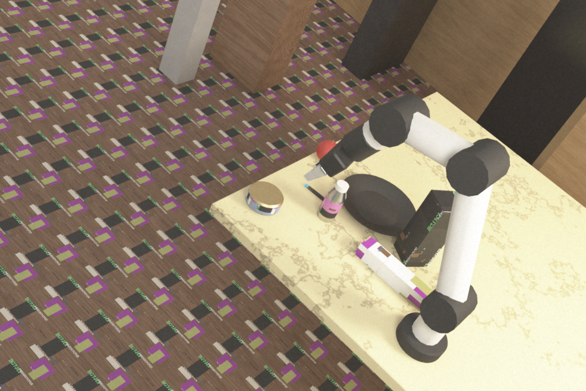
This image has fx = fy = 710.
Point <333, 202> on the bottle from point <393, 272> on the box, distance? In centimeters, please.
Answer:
21 cm.
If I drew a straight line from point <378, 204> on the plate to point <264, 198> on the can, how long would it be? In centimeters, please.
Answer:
34 cm.
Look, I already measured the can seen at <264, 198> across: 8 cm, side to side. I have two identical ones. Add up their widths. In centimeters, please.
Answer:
16 cm.
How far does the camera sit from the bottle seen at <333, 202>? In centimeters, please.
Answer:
160 cm.
